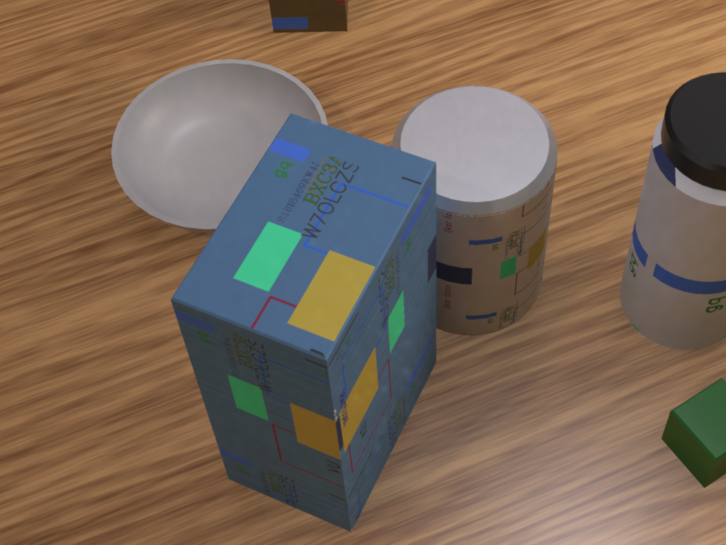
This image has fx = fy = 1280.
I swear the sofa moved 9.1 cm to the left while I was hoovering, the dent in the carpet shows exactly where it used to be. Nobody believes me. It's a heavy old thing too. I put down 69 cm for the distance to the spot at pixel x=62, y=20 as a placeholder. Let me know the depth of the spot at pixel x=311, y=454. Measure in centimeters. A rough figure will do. 53
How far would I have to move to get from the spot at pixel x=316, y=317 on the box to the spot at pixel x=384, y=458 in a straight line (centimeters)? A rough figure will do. 16
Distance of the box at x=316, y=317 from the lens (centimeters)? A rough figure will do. 46
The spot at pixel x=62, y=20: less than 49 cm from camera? no
